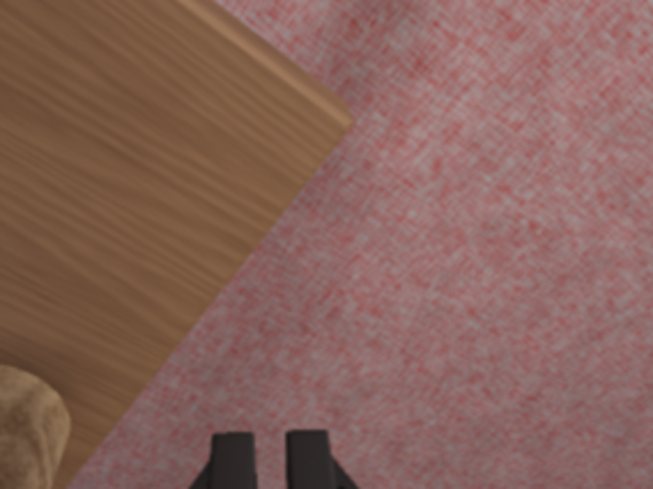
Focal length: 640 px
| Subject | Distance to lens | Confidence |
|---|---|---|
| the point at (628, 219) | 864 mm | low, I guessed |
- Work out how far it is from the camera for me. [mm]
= 986
